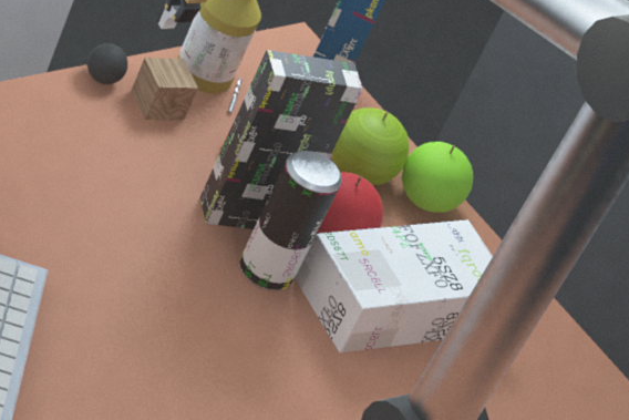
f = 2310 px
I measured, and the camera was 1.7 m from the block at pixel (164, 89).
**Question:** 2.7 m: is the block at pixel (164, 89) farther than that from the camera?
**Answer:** no

